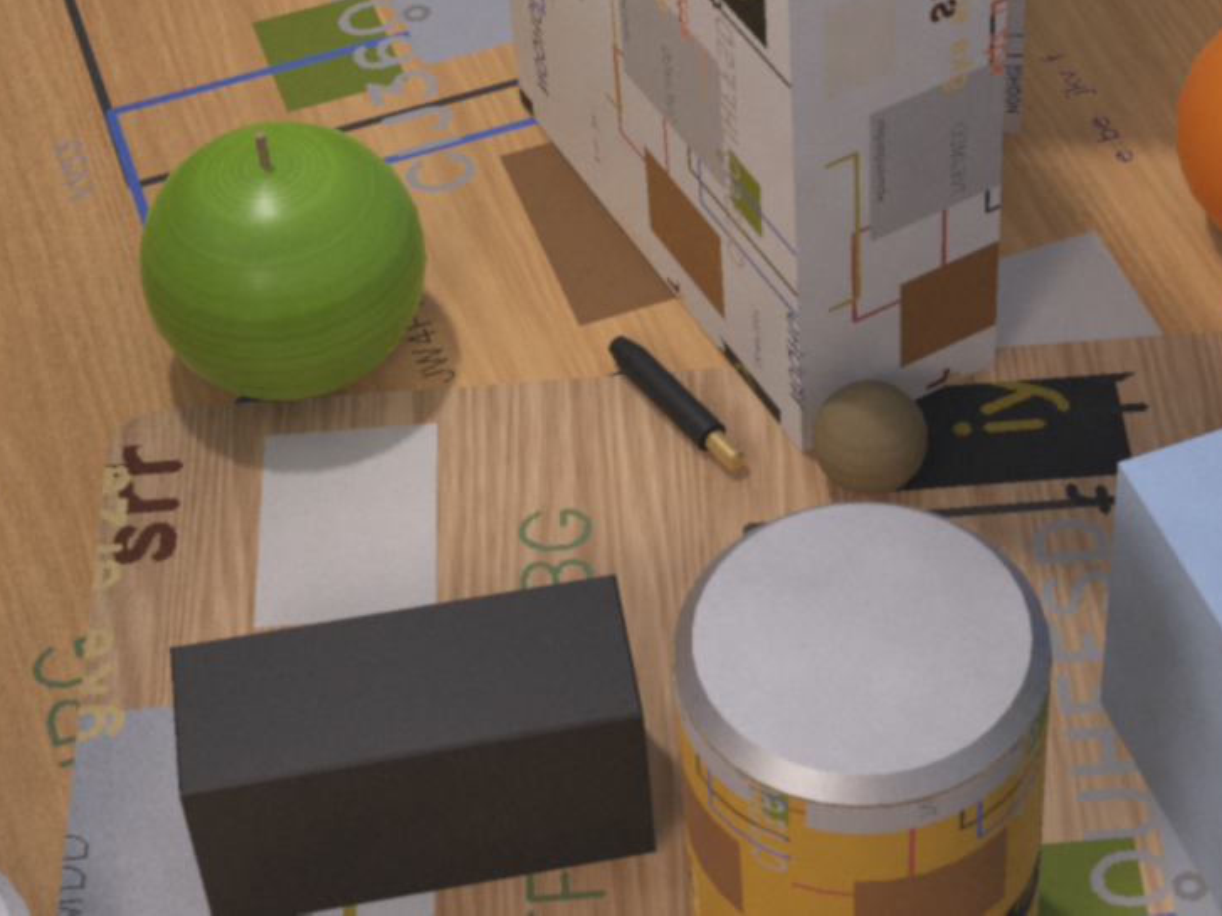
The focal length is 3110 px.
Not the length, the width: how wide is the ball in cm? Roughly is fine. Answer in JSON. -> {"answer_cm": 3}
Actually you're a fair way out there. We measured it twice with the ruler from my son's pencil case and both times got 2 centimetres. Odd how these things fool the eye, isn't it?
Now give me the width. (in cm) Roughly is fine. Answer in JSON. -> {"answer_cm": 2}
